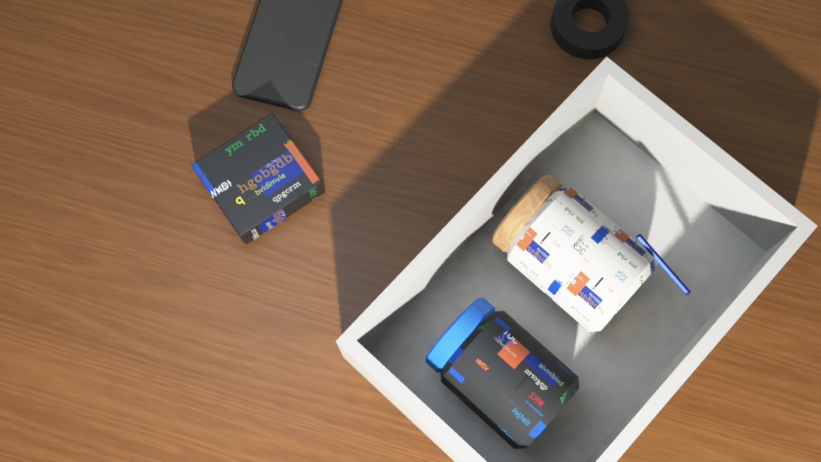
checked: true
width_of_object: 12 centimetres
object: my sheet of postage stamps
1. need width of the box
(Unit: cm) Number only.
7.7
